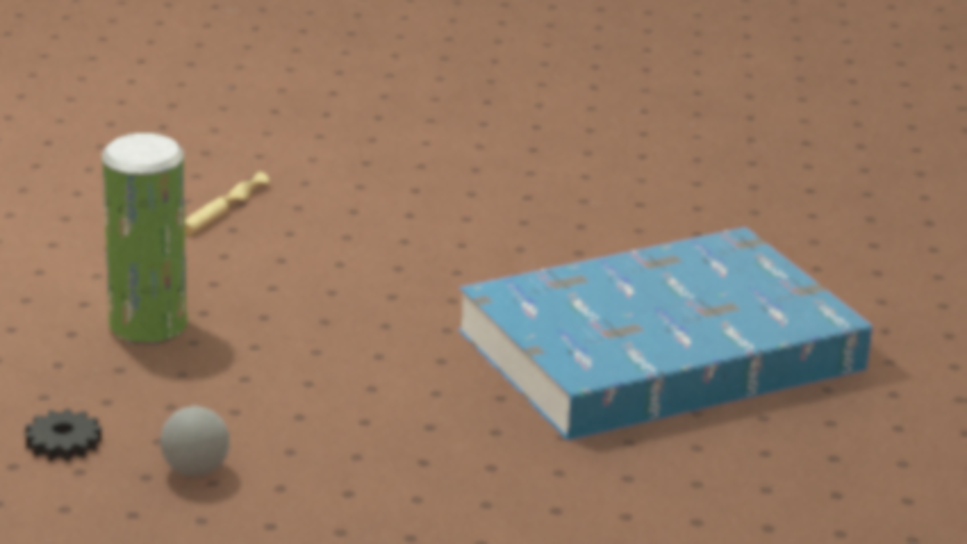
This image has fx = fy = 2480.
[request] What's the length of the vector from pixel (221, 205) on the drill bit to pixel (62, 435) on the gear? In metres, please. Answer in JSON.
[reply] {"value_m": 0.33}
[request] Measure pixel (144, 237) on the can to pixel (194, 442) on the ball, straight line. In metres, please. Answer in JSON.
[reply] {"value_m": 0.18}
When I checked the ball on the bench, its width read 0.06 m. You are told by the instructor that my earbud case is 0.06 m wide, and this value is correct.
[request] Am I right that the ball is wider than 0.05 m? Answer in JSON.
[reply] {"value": true}
